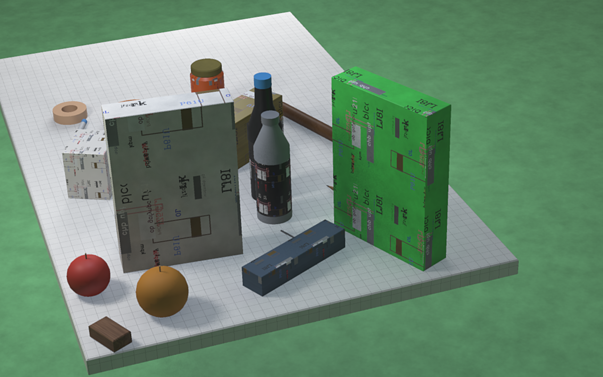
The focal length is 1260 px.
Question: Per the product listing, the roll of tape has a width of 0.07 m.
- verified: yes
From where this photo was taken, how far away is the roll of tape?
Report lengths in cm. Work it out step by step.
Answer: Real size = 7.0 cm (your figure)
Endpoints: (53, 115), (87, 110)
Apparent size = sqrt((87 - 53)^2 + (115 - 110)^2) = 34 px
Depth = focal length * real size / apparent size = 1260 * 7.0 / 34 = 259.4 cm
